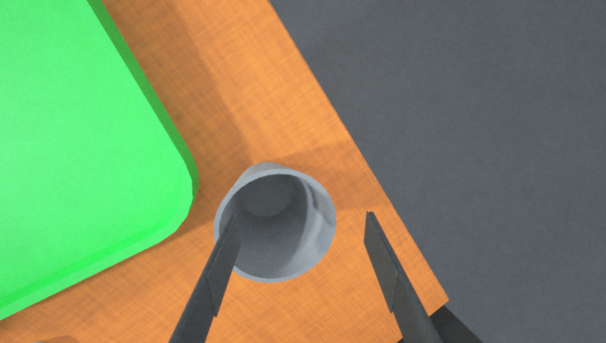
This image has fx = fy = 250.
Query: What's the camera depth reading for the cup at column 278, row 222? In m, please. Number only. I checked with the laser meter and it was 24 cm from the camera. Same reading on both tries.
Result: 0.24
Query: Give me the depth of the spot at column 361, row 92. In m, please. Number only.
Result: 0.98
